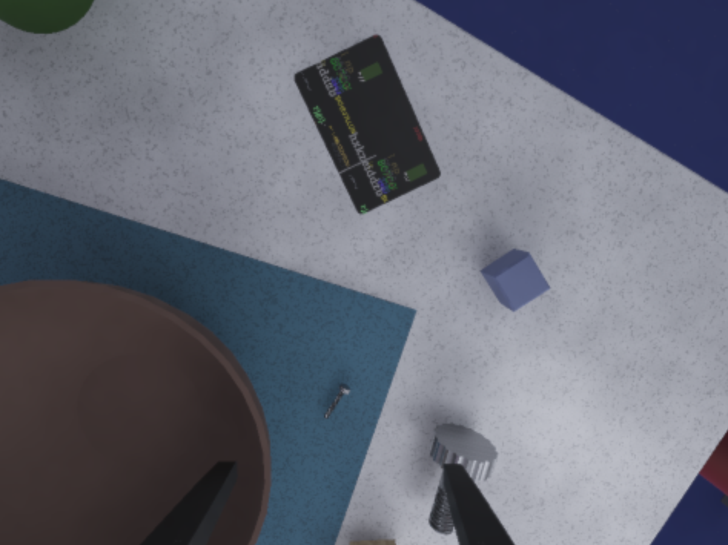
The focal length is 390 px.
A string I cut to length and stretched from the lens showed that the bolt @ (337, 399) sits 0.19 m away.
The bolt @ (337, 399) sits 0.19 m from the camera.
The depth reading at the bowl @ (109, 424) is 0.19 m.
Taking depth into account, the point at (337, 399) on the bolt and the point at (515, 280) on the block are 0.1 m apart.
